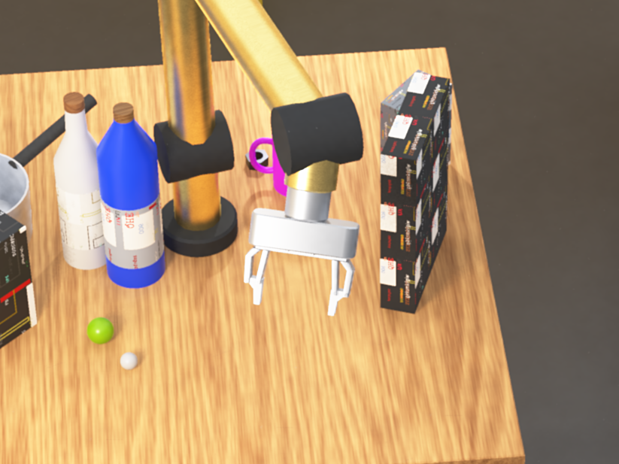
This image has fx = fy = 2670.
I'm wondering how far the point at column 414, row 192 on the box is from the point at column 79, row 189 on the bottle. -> 1.7 feet
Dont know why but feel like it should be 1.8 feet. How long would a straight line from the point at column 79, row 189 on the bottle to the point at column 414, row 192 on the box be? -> 1.7 feet
